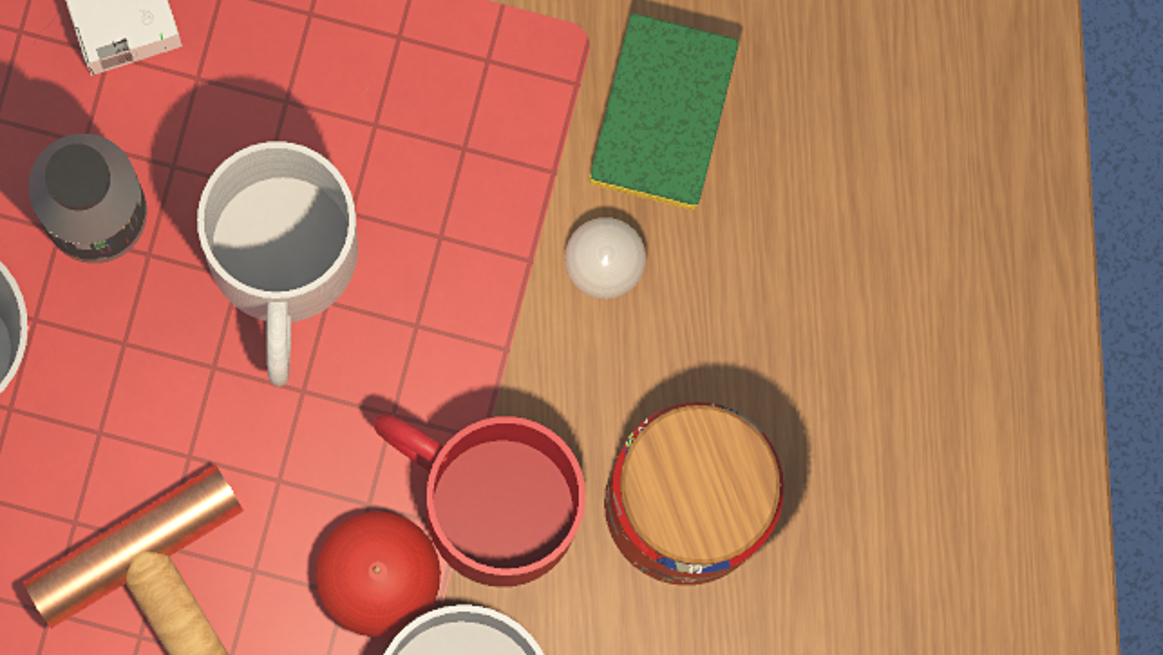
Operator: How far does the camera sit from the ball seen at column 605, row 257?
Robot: about 2.36 meters
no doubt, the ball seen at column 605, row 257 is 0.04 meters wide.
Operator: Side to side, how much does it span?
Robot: 0.04 meters
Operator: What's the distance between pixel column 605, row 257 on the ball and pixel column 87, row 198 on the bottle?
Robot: about 0.27 meters
